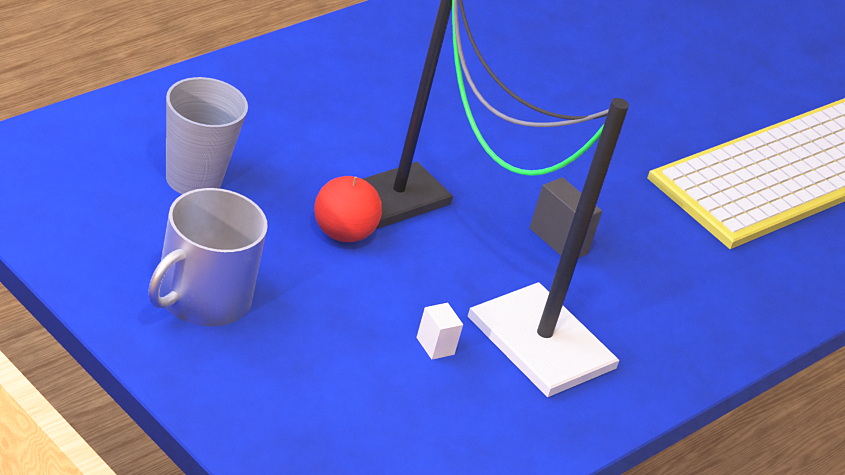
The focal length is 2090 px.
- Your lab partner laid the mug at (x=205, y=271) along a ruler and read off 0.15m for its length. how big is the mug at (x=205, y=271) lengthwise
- 0.15m
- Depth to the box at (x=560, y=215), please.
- 2.46m
